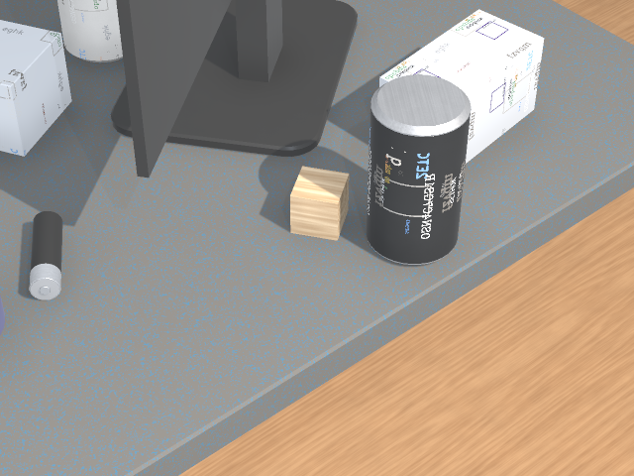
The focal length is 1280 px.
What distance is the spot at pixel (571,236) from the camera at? 213.5 cm
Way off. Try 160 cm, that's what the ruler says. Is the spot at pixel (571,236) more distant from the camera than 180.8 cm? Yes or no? no
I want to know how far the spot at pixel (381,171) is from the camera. 63.8 cm
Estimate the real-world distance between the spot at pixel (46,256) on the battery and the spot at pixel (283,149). 15.7 cm
